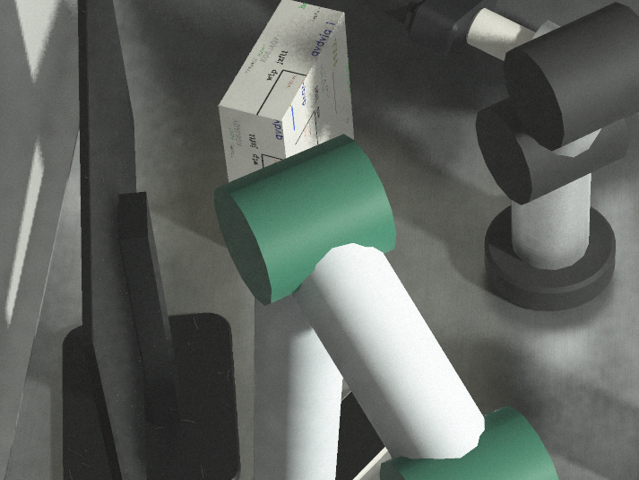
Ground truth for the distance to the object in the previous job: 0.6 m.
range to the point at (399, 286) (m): 1.4
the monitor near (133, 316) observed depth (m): 2.2
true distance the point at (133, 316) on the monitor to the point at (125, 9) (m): 0.6
